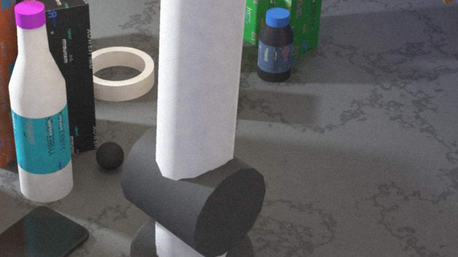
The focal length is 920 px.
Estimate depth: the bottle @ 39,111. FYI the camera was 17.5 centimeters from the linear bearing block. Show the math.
Real size ≈ 5.9 cm
Endpoints: (10, 103), (66, 99)
Apparent size = √((66 - 10)² + (103 - 99)²) = 56 px
Distance from the camera = focal length · real size / apparent size = 920 · 5.9 / 56 = 96.9 cm
